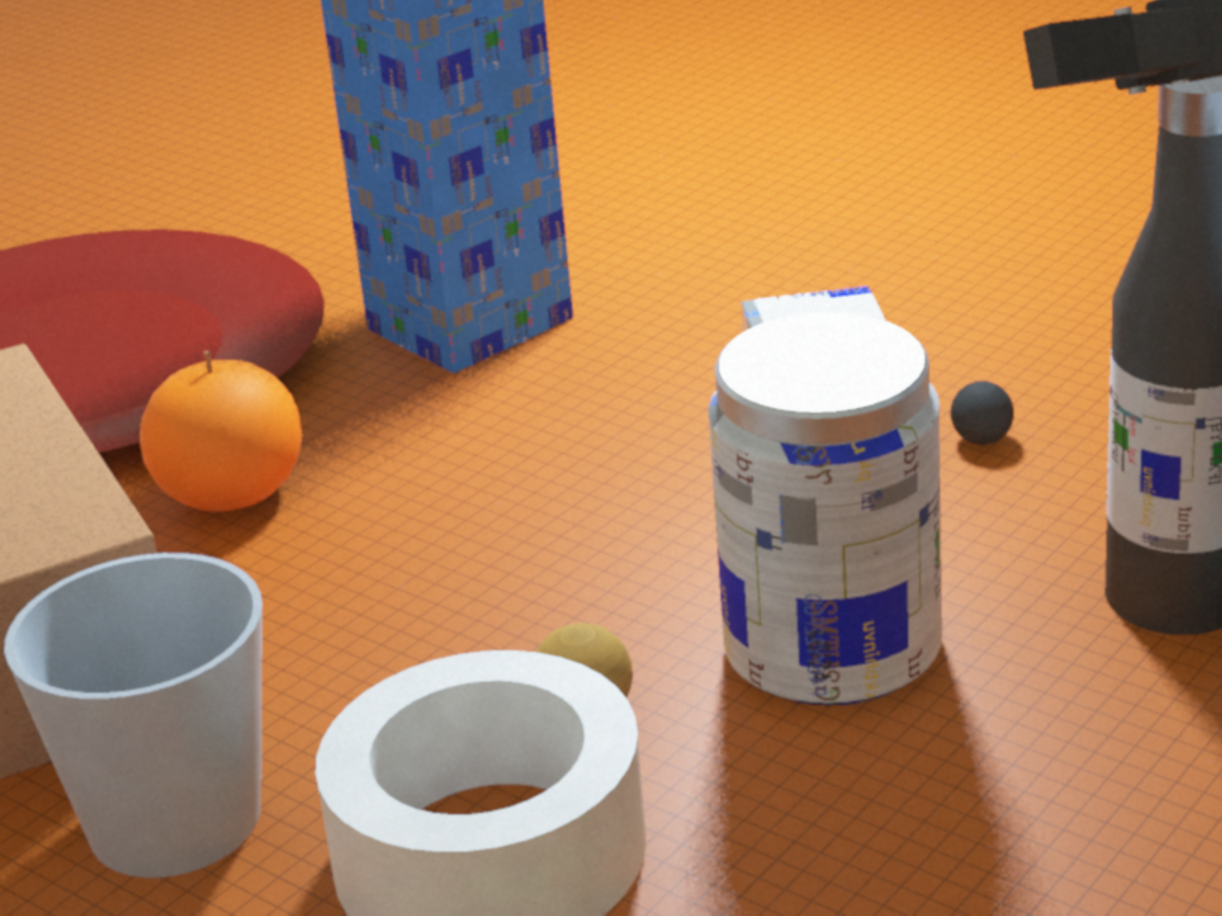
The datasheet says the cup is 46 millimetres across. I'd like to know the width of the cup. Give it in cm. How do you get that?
True size = 4.6 cm (given)
Answer: 4.6 cm
